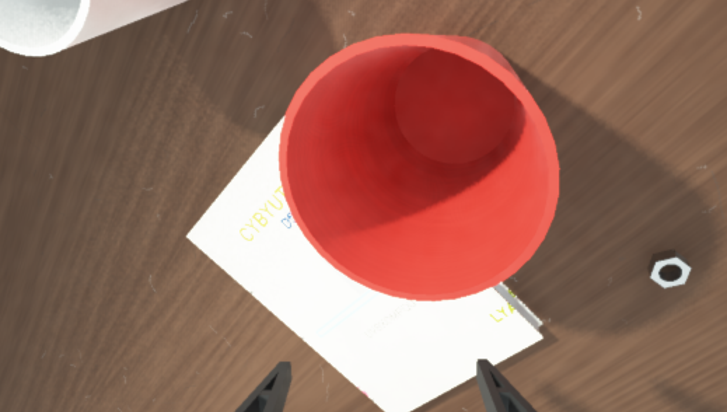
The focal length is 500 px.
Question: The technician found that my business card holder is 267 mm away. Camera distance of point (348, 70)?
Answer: 169 mm.

